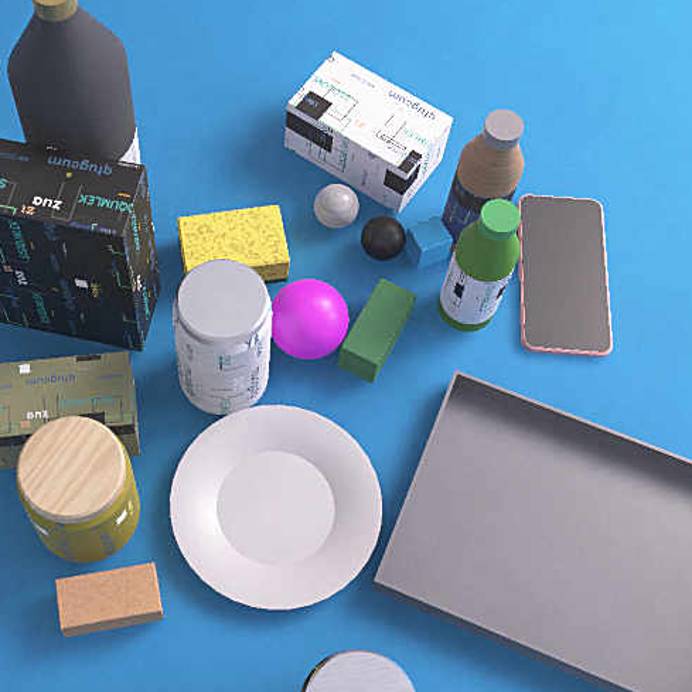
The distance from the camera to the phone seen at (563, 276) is 1032 mm.
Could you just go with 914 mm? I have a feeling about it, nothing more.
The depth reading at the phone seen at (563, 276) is 1032 mm.
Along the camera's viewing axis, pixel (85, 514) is 796 mm out.
